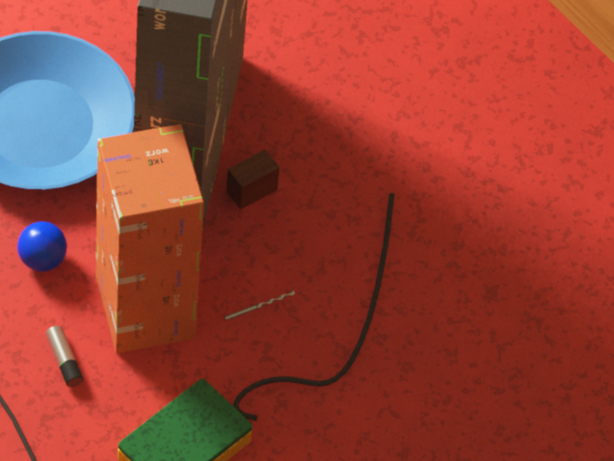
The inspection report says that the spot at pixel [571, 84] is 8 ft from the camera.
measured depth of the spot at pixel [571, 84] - 8 ft
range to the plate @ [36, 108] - 8 ft
